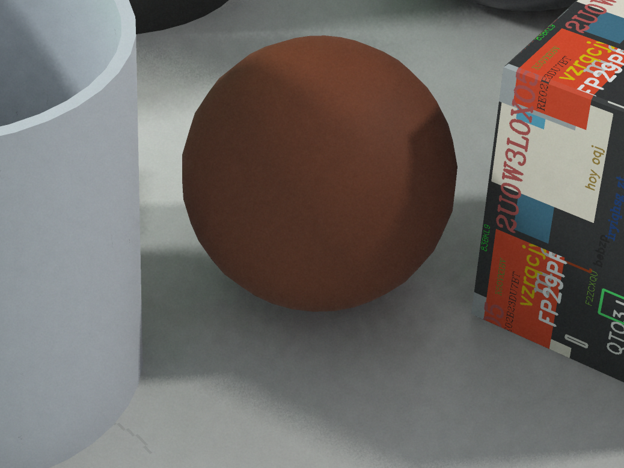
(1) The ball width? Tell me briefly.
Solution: 6.5 centimetres wide.
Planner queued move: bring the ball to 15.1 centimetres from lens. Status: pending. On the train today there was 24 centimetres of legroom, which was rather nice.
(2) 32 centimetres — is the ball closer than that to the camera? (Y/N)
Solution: N
